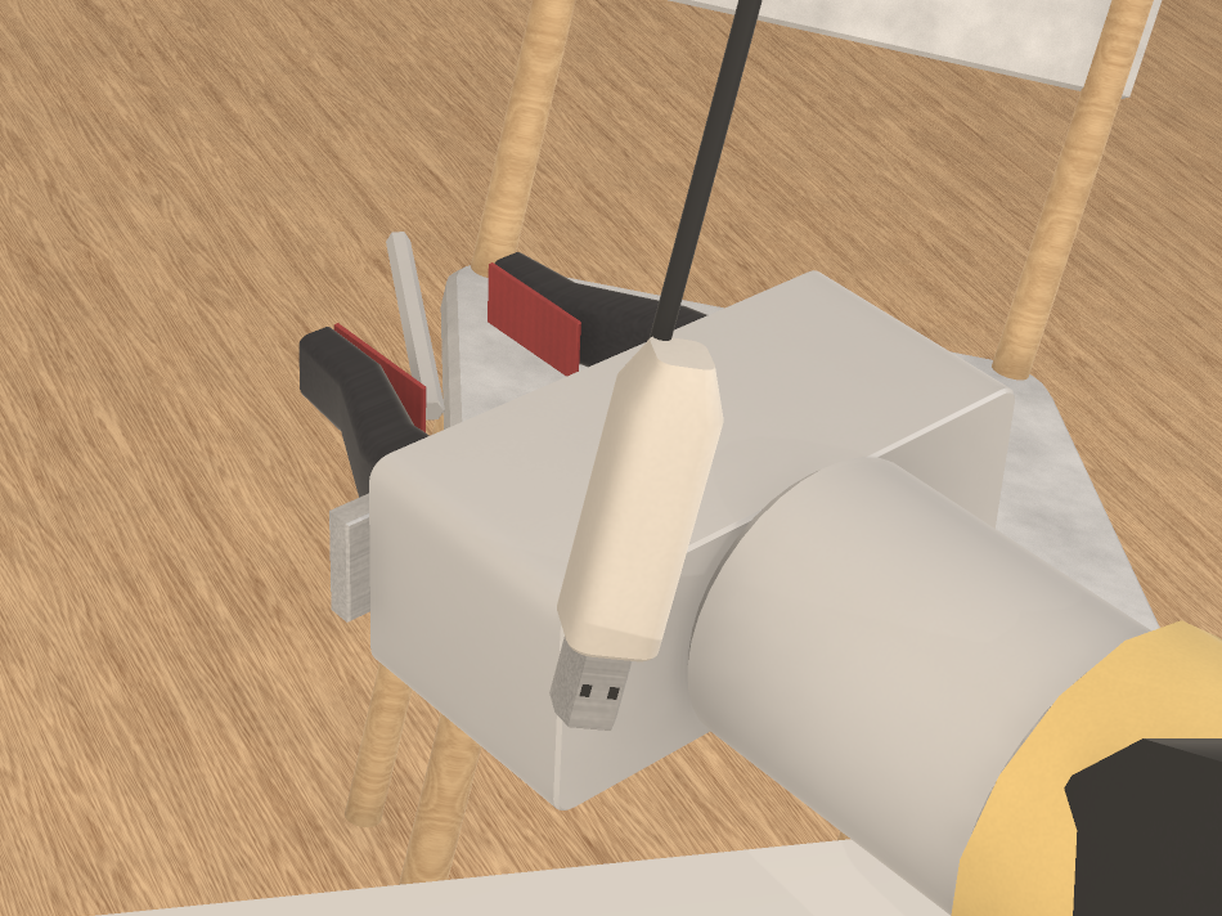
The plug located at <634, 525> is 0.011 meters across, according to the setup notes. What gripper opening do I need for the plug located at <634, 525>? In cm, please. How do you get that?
True size = 1.1 cm (from the question)
So the width is 1.1 cm.
